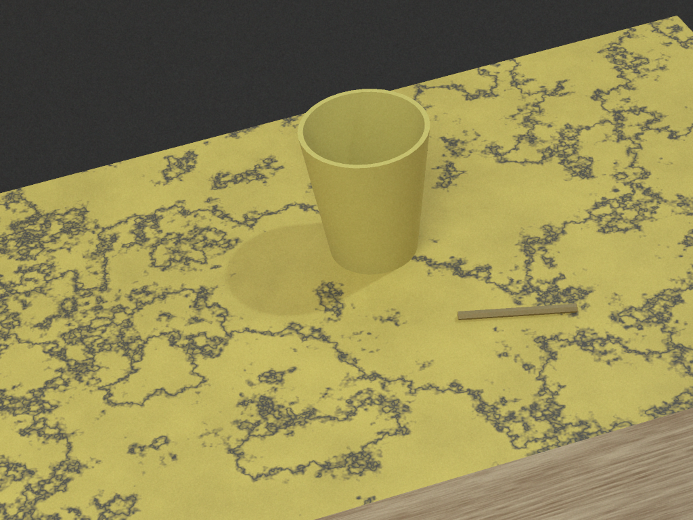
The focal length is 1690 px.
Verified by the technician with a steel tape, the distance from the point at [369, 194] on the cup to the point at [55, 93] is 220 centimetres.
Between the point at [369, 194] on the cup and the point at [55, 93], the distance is 220 centimetres.
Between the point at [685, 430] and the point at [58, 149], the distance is 218.8 centimetres.
